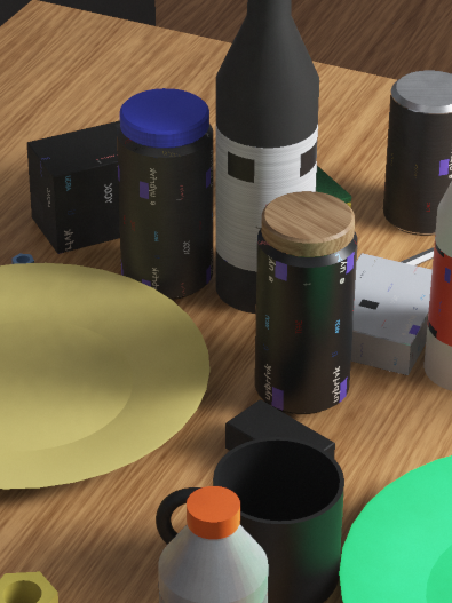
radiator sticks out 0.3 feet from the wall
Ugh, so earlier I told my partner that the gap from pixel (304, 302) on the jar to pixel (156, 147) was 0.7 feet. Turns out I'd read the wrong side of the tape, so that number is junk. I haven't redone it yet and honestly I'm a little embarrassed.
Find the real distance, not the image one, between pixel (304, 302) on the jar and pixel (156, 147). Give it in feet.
Approximately 0.6 feet.
